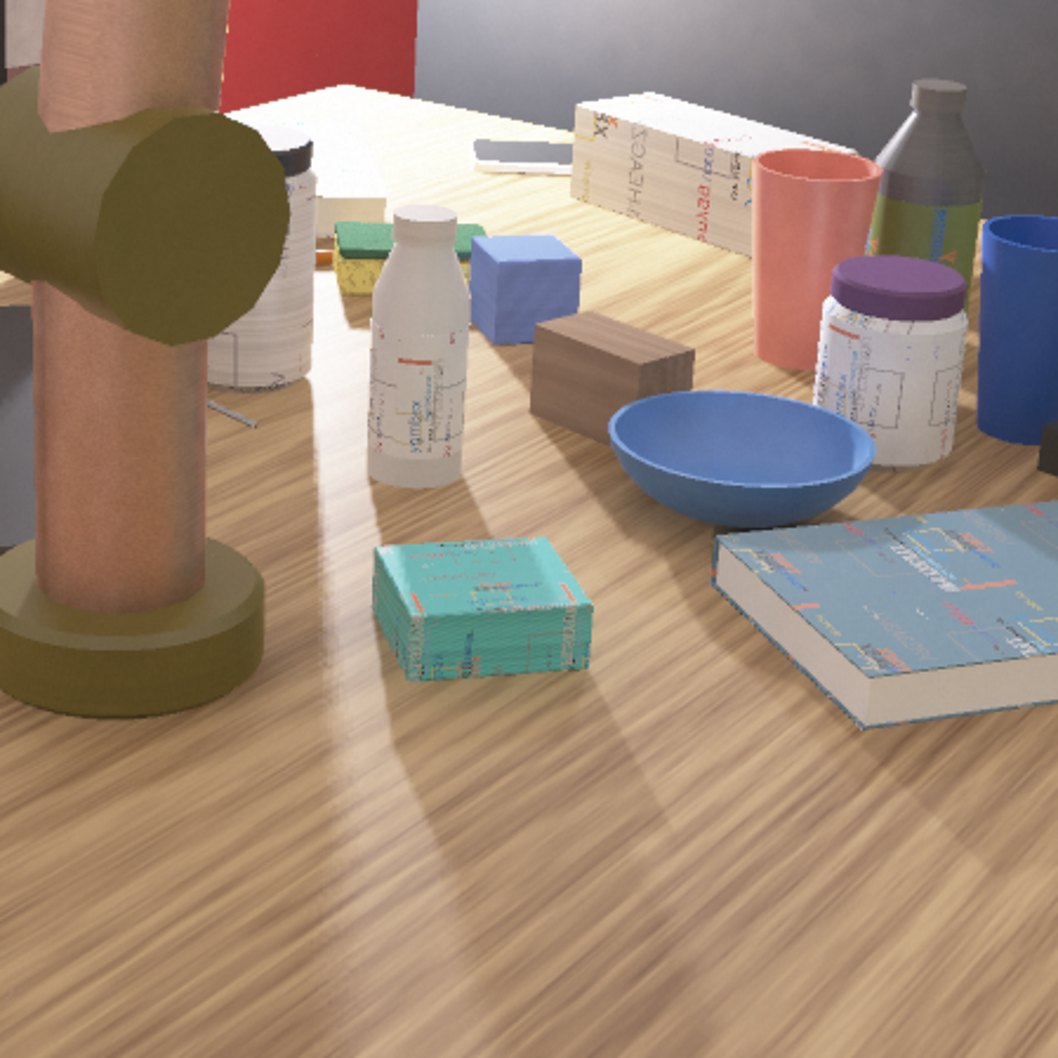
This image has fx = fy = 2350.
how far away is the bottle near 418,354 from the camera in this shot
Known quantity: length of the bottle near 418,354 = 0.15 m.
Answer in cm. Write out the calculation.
Actual size = 15.0 cm, as given
Opposite edges: (412, 487), (426, 207)
Size in pixels = sqrt((426 - 412)^2 + (487 - 207)^2) = 280 px
Depth = focal length * actual size / size in pixels = 2350 * 15.0 / 280 = 125.9 cm
